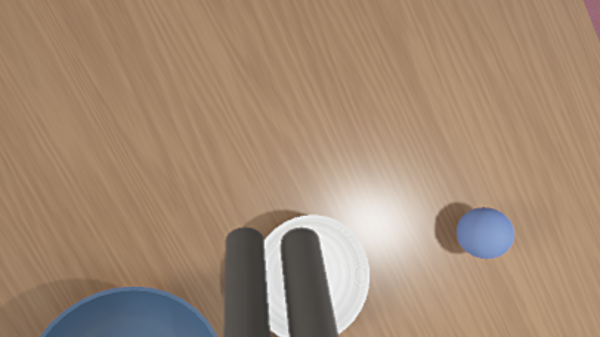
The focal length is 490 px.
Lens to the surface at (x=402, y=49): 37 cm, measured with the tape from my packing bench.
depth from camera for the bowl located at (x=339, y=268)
34.4 cm
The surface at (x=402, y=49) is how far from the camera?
37 cm
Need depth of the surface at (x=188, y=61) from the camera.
31 cm
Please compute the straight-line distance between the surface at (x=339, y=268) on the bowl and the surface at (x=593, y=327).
23.8 cm
